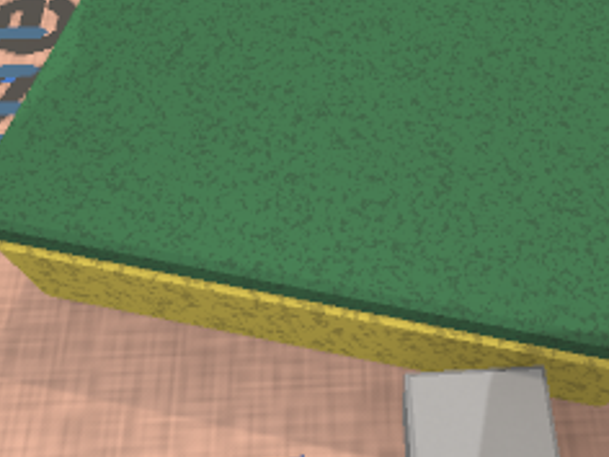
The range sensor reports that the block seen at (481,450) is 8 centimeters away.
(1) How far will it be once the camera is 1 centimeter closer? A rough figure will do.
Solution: 7 centimeters
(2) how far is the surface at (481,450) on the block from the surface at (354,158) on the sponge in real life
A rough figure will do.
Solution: ~4 centimeters
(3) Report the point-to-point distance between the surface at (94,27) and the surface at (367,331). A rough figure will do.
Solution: ~6 centimeters
